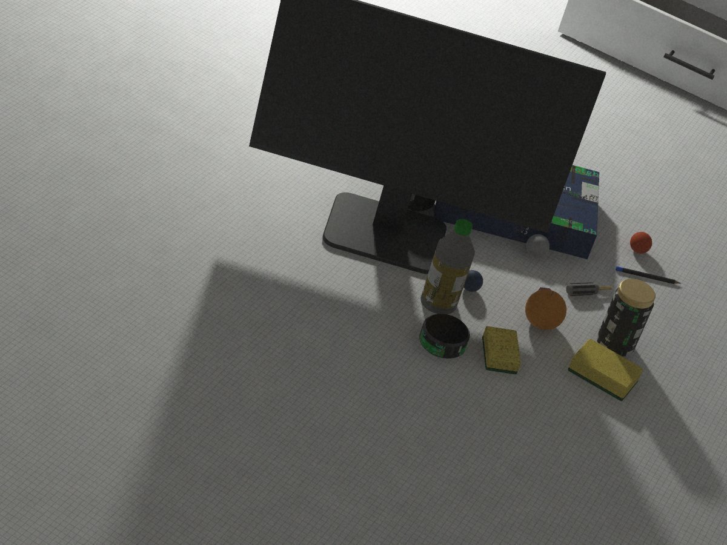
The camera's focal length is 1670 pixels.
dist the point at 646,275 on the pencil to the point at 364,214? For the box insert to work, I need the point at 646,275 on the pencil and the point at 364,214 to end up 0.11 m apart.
Straight line: 0.56 m.

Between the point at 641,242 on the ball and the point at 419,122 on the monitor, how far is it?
Somewhere around 0.56 m.

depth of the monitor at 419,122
2.97 m or so.

